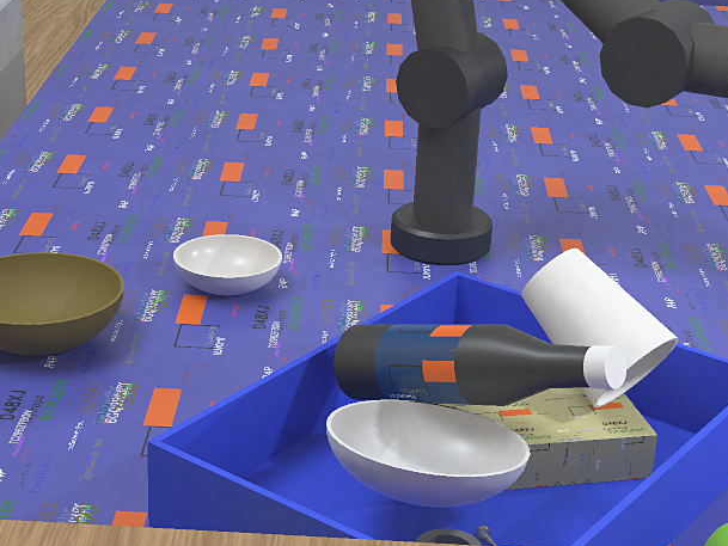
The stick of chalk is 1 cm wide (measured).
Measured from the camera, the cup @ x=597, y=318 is 115.6 cm away.
